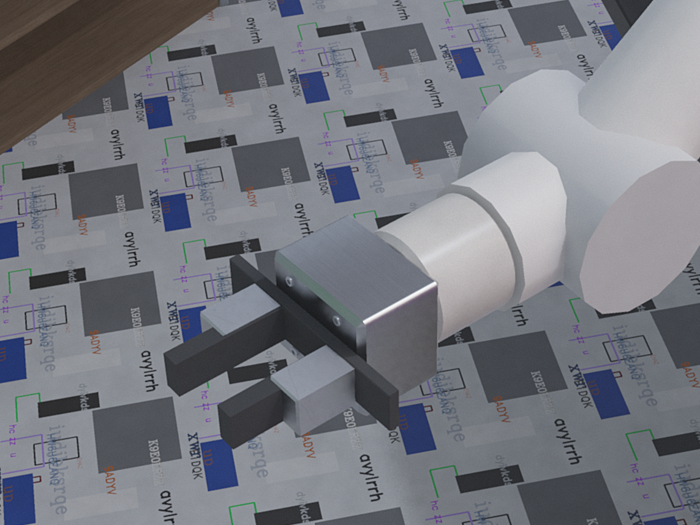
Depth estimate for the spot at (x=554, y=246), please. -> roughly 775 mm
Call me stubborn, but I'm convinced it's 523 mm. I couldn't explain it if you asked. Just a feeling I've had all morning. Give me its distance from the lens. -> roughly 775 mm
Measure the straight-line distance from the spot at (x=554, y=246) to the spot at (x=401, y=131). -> roughly 1687 mm
